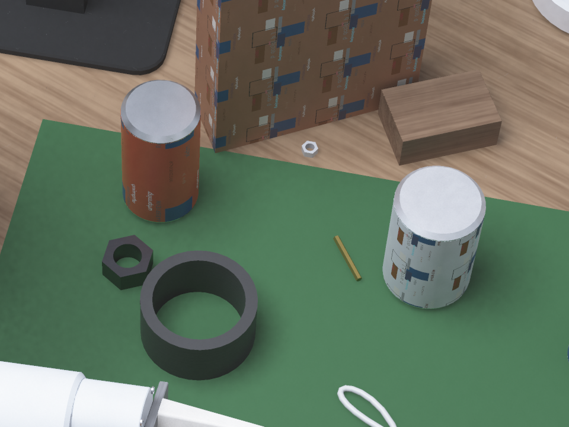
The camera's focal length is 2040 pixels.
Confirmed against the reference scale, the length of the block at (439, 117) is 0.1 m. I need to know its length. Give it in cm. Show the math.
Physical size ≈ 10.0 cm (as stated)
So the length is 10.0 cm.
